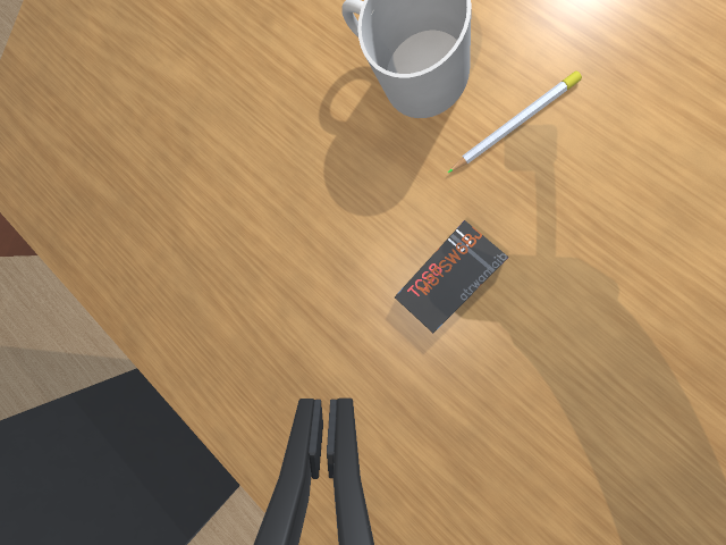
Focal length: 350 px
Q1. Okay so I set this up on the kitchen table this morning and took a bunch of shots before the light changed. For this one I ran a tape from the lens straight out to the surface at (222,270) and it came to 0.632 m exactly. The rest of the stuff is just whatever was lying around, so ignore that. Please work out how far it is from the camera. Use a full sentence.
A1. The range from the camera to the surface at (222,270) is 0.632 m.

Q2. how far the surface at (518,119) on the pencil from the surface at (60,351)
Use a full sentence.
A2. As the crow flies, the surface at (518,119) on the pencil to the surface at (60,351) is 2.637 m.

